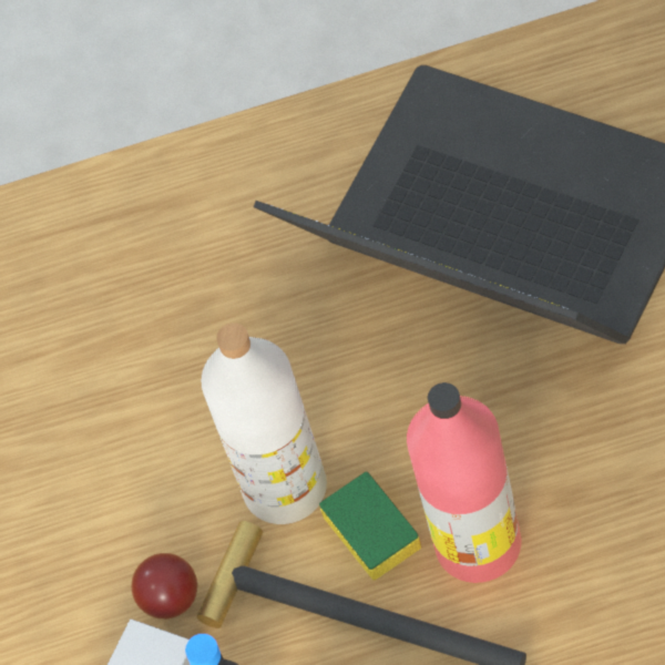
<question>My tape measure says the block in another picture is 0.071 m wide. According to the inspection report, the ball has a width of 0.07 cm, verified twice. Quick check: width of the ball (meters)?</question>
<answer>About 0.07 m, going by the photo. Is 0.07 cm a typo?</answer>
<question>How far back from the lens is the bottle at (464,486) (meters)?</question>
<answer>Roughly 2.82 m</answer>
